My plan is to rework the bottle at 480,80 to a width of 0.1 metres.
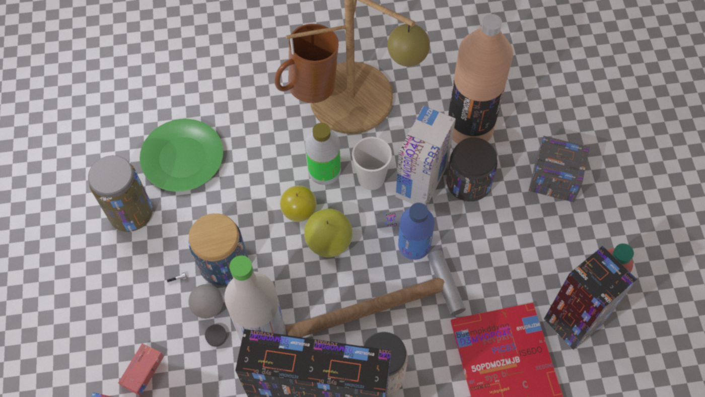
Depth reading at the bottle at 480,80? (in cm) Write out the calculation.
Physical size ≈ 8.6 cm
Opposite edges: (454, 75), (506, 83)
Apparent size = √((506 - 454)² + (83 - 75)²) = 53 px
Focal length ≈ 880 px
Depth = focal length × physical size / apparent size = 880 × 8.6 / 53 = 142.8 cm
